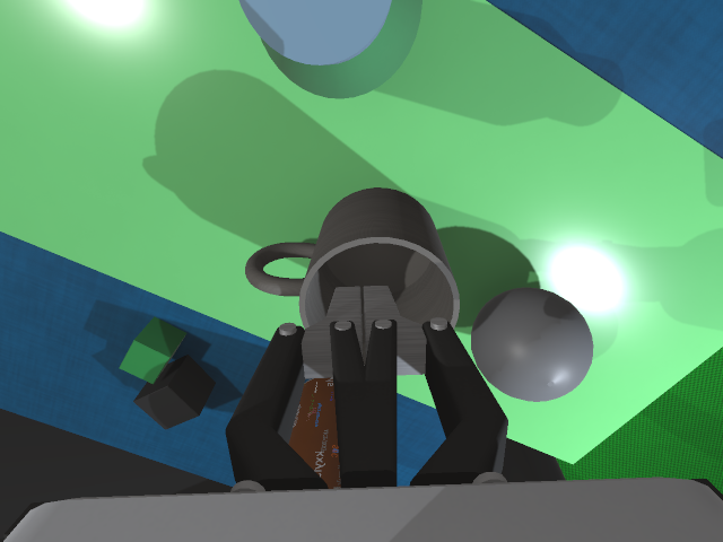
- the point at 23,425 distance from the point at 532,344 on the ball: 21.3 inches
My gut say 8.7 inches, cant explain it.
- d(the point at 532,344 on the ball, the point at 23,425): 21.3 inches
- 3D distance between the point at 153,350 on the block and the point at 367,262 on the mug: 6.7 inches
